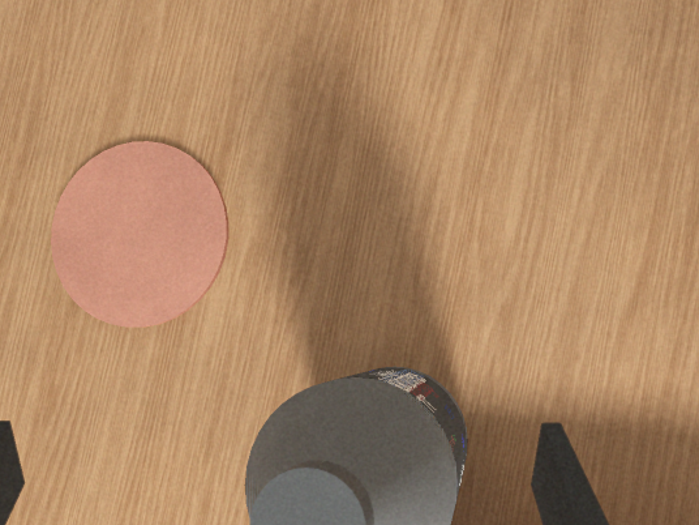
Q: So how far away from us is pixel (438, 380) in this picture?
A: Approx. 14.9 inches
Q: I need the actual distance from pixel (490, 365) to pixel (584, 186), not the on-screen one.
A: Approx. 3.8 inches
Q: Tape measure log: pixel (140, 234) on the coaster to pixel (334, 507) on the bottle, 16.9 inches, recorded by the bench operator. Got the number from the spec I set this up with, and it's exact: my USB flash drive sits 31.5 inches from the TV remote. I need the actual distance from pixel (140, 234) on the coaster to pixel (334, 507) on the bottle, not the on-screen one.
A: 16.9 inches
